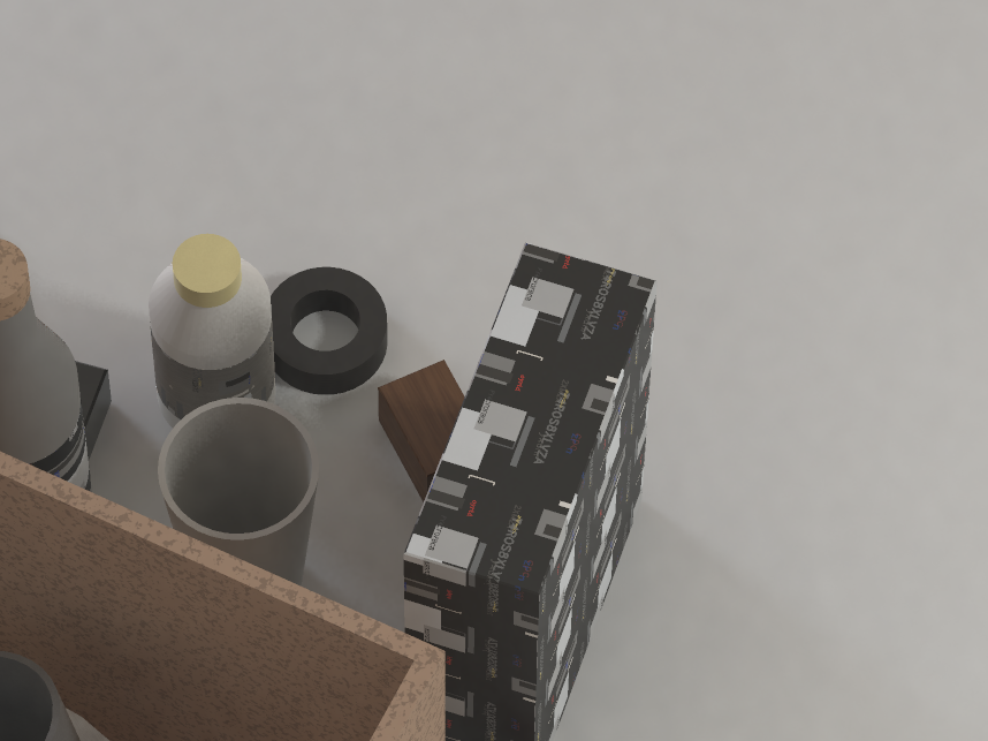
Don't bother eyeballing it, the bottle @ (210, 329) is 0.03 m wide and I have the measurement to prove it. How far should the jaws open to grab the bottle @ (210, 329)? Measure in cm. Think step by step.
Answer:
True size = 3.0 cm (as stated)
So the width is 3.0 cm.
